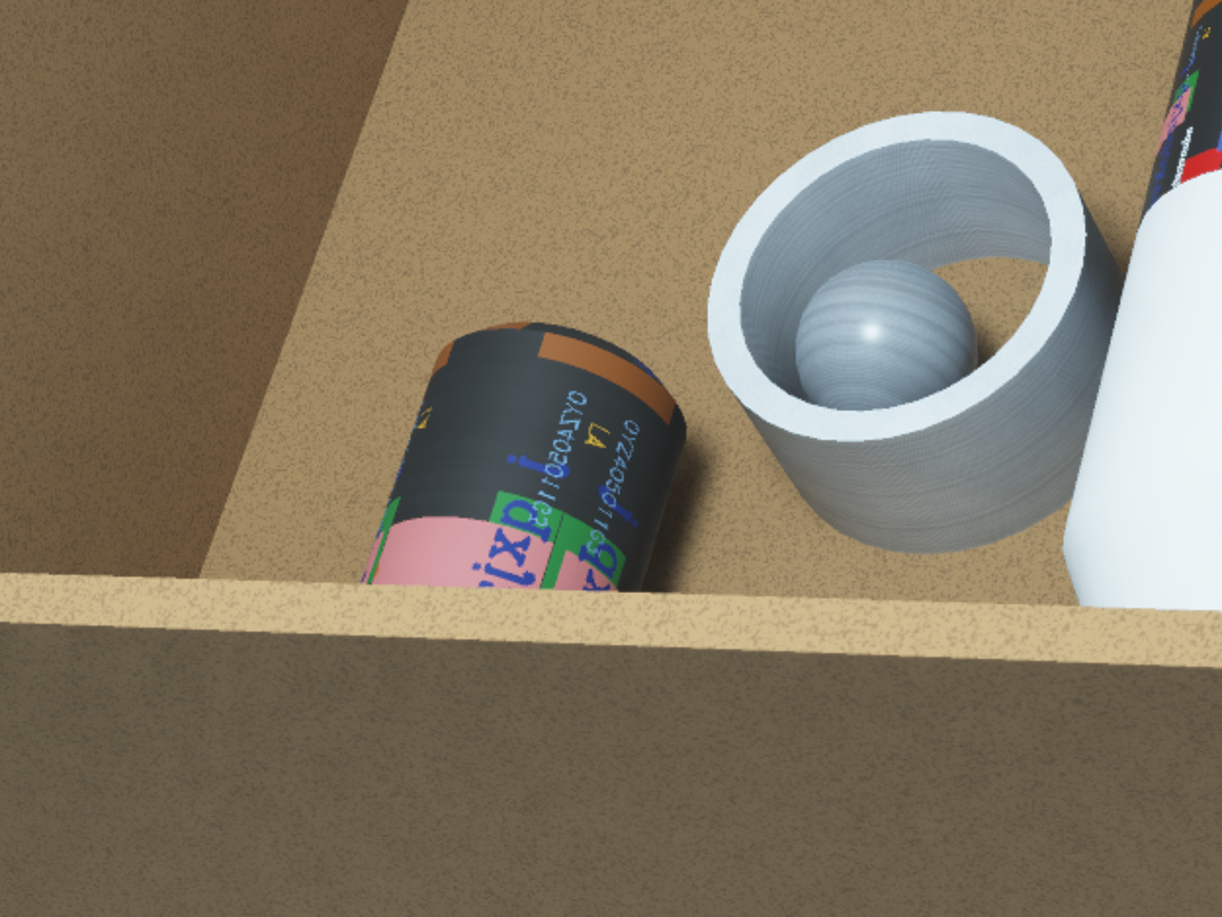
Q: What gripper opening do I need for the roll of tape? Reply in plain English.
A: Just about 8.9 cm.
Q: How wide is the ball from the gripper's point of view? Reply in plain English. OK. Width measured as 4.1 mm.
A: That 4.1 mm doesn't fit this picture. I'd estimate 4.1 cm.
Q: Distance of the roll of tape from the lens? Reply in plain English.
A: It's about 96.8 cm away.
